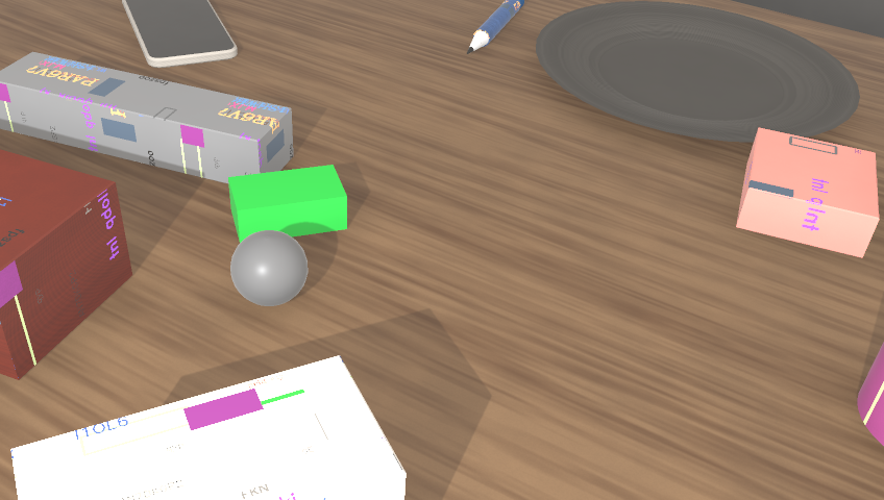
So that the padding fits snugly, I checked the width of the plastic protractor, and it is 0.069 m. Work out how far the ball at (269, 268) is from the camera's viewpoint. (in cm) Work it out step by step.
Physical size ≈ 3.8 cm
Edges: (230, 268), (307, 268)
Apparent size = 307 - 230 = 77 px
Focal length ≈ 890 px
Depth = focal length · physical size / apparent size = 890 · 3.8 / 77 = 43.9 cm
